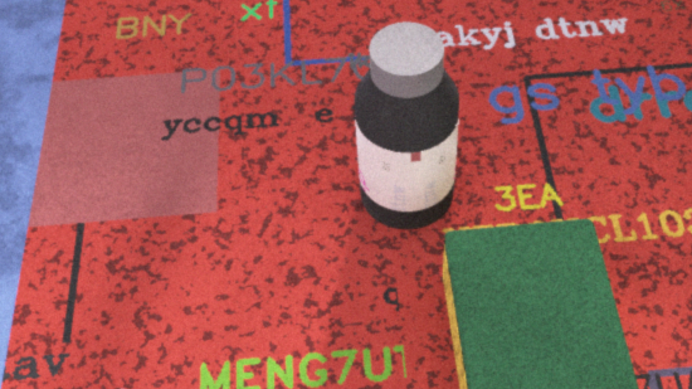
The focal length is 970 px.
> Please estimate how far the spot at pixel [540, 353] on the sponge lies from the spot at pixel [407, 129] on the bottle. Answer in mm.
104 mm
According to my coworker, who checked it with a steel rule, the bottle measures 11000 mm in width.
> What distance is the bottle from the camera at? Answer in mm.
396 mm
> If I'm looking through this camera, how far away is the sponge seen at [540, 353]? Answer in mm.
375 mm
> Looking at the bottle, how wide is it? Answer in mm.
Roughly 43 mm. The 11000 mm figure must have the wrong number or unit.
